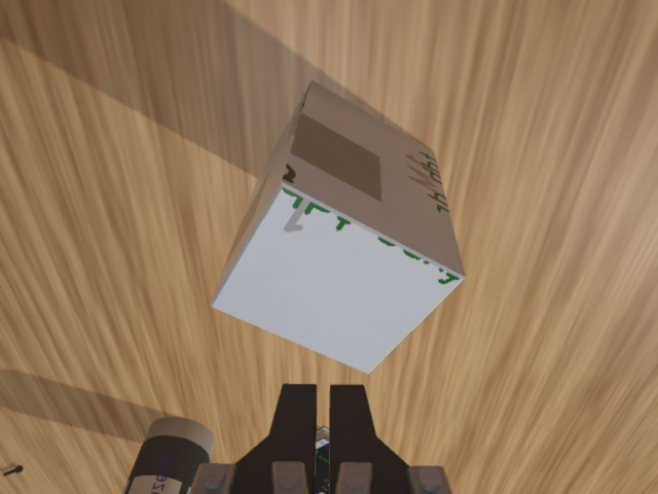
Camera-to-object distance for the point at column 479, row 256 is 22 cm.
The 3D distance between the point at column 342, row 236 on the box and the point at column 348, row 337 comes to 4 cm.
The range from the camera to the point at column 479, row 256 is 22 cm.
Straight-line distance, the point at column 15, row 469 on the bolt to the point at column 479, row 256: 38 cm.
